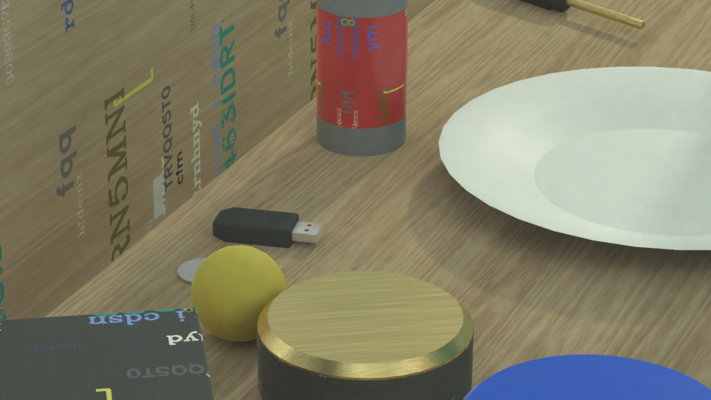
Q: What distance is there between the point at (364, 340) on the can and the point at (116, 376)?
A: 119 mm
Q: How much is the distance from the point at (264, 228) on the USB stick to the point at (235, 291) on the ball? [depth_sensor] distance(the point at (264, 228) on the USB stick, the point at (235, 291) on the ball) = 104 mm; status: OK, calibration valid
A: 104 mm
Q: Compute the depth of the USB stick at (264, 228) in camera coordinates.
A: 983 mm
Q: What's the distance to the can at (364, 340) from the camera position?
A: 835 mm
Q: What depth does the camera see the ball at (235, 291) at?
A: 882 mm
